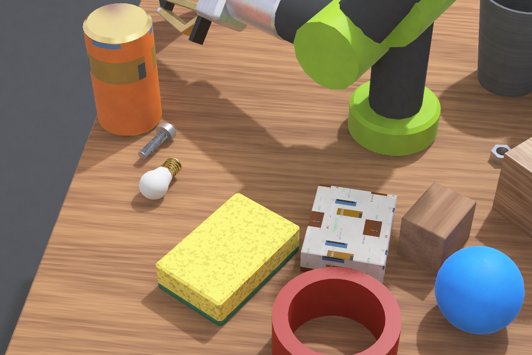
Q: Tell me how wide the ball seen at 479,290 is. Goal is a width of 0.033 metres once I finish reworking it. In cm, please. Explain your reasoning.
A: Depth ≈ 75.2 cm
Edge pixels: (435, 293), (524, 286)
Span in pixels = √((524 − 435)² + (293 − 286)²) = 89 px
Focal length ≈ 940 px
Real span = depth × span in pixels / focal length = 75.2 × 89 / 940 = 7.1 cm
